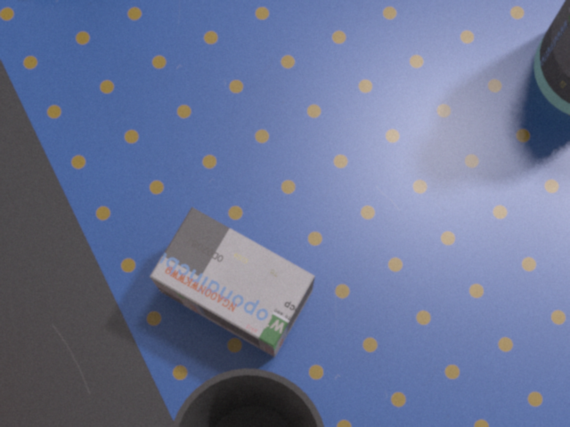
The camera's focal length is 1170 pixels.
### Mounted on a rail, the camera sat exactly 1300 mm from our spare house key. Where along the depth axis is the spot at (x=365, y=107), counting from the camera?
Depth: 652 mm.

